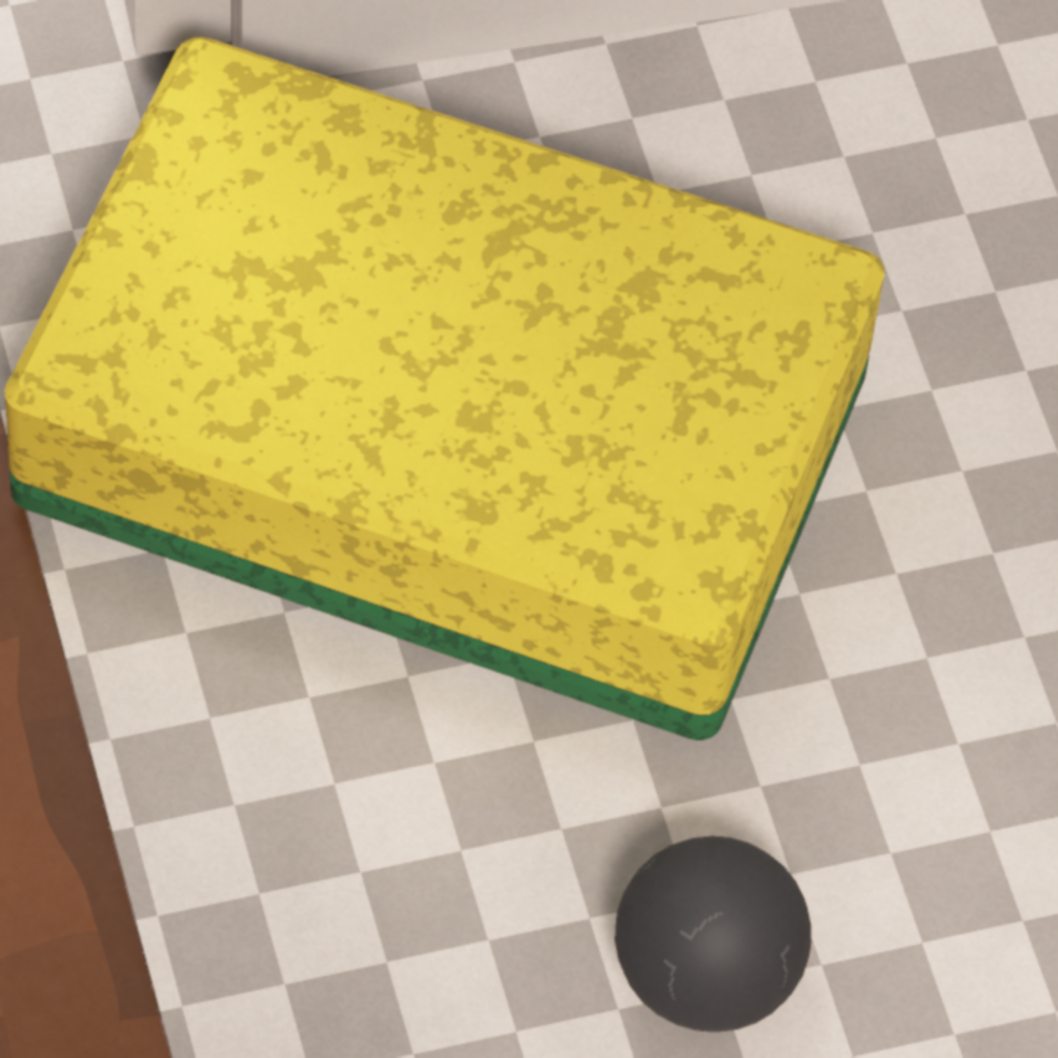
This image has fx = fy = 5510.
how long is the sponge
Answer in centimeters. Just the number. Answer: 10.6
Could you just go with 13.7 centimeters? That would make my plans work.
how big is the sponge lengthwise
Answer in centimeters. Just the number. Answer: 10.6
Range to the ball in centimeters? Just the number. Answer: 69.8
